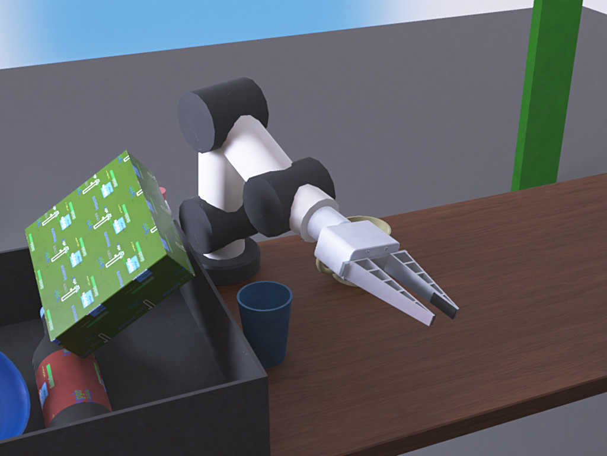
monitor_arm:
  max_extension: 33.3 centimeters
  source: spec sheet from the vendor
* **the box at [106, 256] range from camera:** 102.3 centimeters
